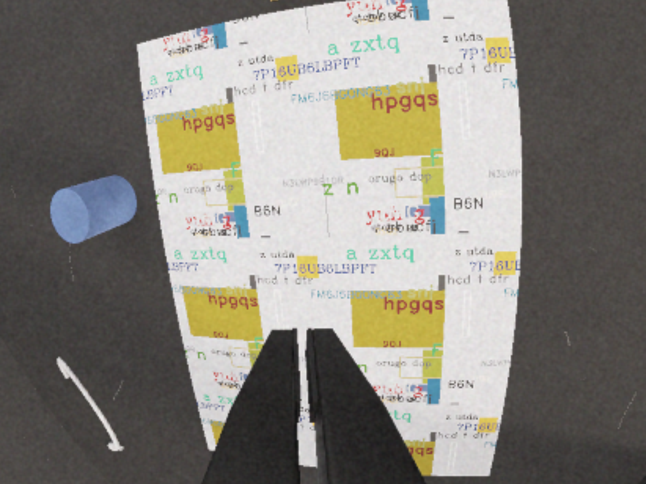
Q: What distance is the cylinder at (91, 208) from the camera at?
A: Its depth is about 22.1 cm.
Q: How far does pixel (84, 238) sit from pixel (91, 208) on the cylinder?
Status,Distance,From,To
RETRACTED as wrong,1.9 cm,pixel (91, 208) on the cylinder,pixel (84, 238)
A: I'd say 1.8 cm.
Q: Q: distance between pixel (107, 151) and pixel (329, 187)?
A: Just about 14.7 cm.
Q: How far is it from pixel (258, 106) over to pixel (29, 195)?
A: Around 20.4 cm, point to point.
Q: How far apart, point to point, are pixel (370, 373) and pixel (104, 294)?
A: The distance is about 19.4 cm.
